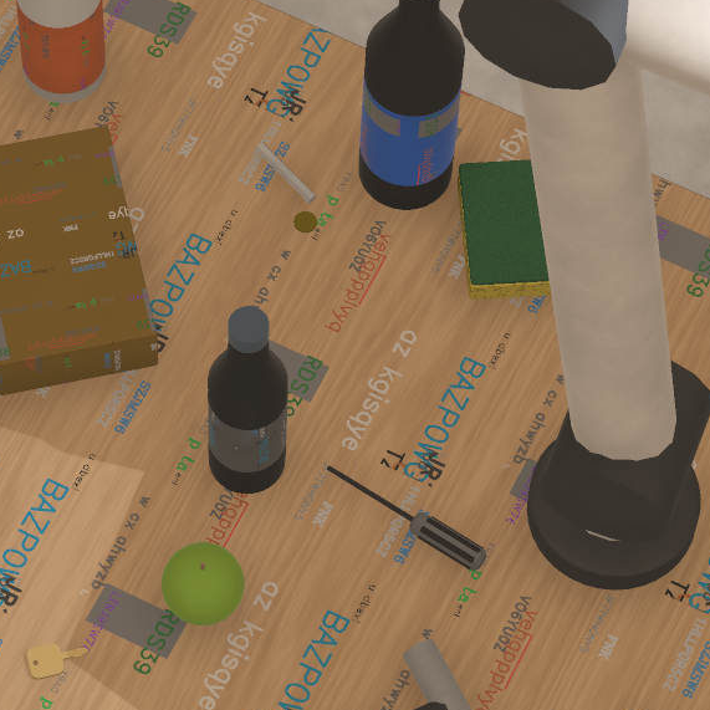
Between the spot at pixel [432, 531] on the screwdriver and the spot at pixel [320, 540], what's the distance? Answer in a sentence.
That's roughly 9 centimetres.

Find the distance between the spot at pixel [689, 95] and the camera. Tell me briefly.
Close to 416 centimetres.

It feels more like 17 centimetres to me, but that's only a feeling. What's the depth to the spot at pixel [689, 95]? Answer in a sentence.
I'd estimate 416 centimetres.

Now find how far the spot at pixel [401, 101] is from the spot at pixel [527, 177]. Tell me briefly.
About 18 centimetres.

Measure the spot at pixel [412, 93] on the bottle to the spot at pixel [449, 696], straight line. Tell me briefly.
~46 centimetres

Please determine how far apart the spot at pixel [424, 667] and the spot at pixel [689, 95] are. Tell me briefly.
roughly 142 centimetres

